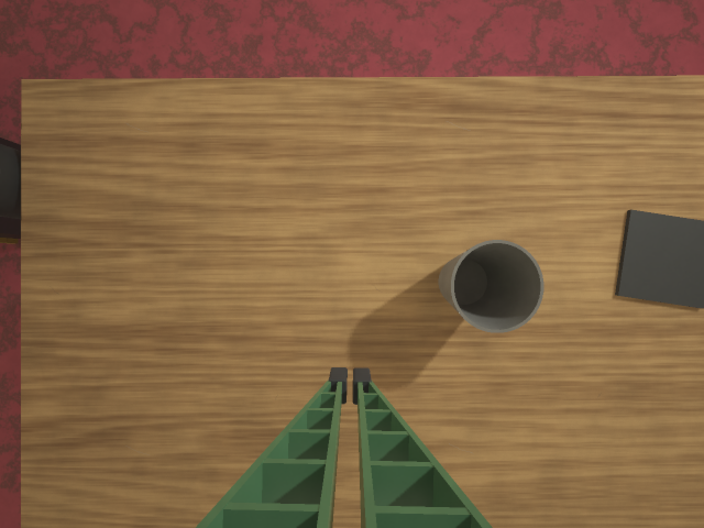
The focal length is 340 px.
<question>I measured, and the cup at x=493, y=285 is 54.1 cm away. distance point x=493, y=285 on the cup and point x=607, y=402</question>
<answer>27.6 cm</answer>
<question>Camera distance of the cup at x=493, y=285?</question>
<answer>54.1 cm</answer>
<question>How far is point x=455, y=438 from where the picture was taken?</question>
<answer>56.3 cm</answer>
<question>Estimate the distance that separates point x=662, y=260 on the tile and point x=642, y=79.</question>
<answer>29.8 cm</answer>
